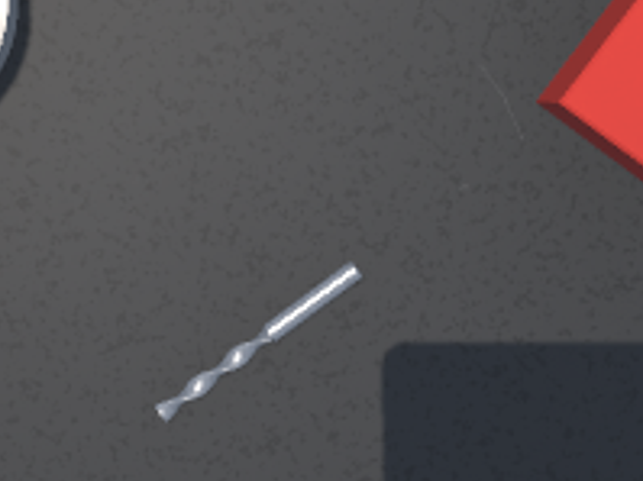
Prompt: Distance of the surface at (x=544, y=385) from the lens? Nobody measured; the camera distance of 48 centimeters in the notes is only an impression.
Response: Close to 34.9 centimeters.

